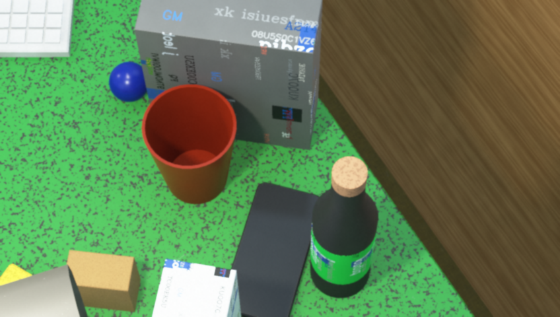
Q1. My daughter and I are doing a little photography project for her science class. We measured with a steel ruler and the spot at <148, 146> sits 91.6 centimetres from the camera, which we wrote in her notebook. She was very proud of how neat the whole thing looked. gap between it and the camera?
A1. 91.6 centimetres, as you mentioned.

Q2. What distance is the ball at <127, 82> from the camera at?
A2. The depth is 100.3 centimetres.

